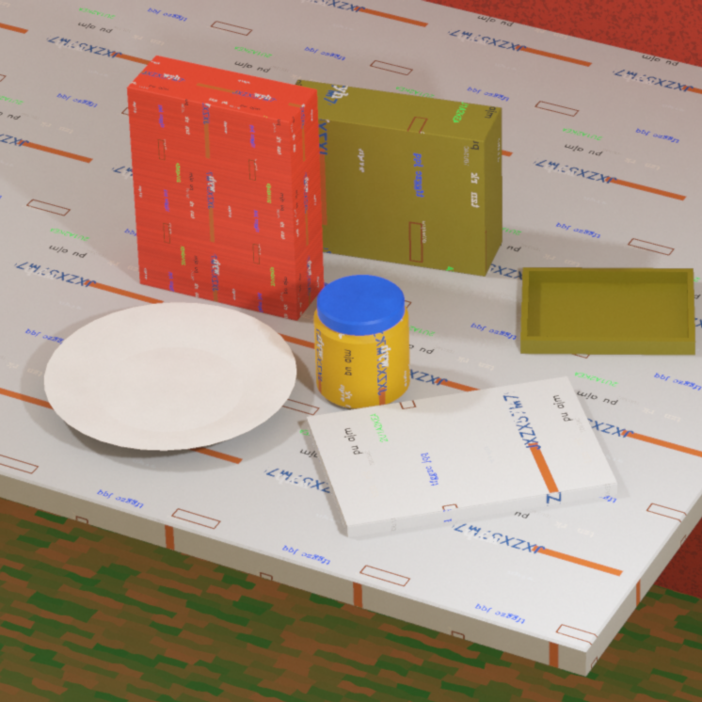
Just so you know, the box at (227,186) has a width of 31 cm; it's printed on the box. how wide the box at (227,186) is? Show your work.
Real size = 31.0 cm, as given
There's nothing to calculate: the width is 31.0 cm.
